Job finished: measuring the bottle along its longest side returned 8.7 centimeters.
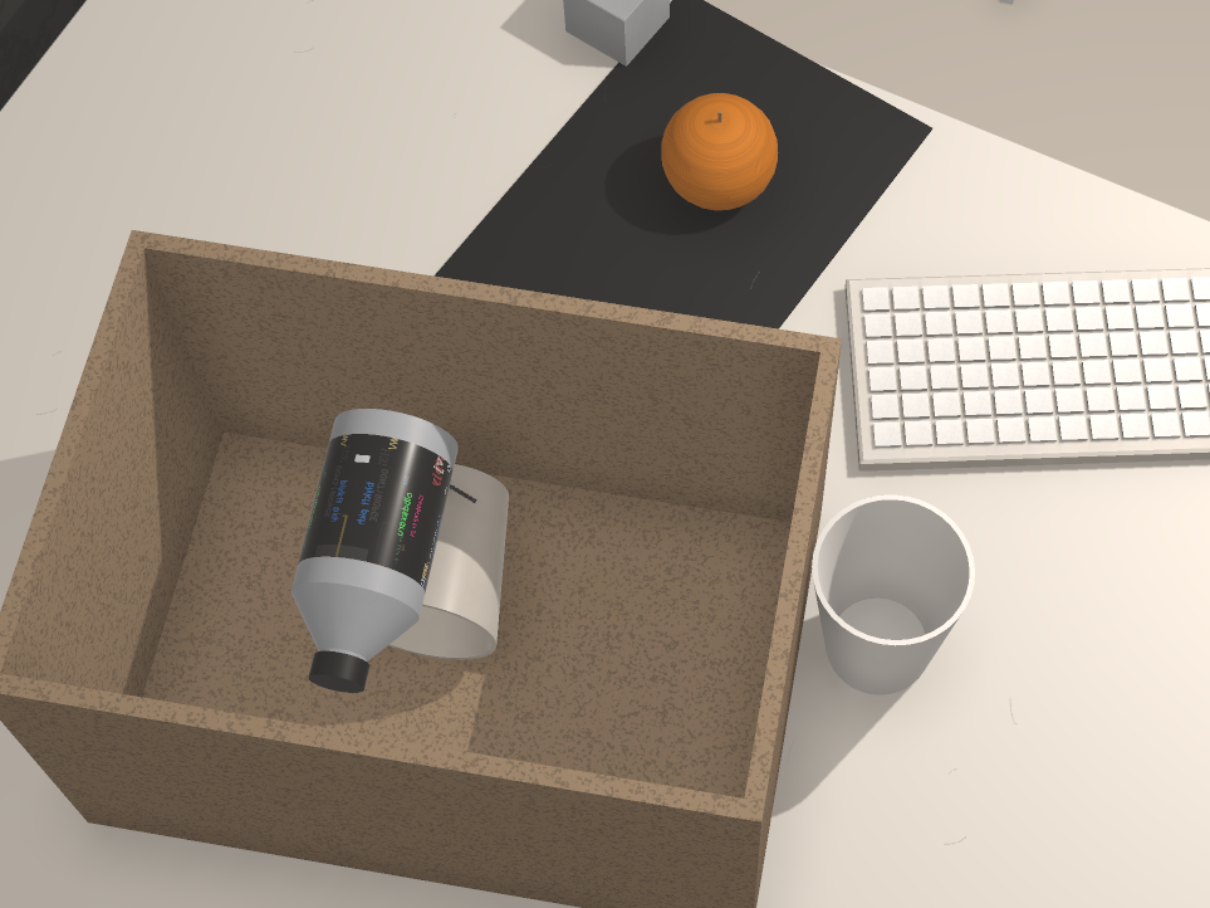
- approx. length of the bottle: 8.7 centimeters
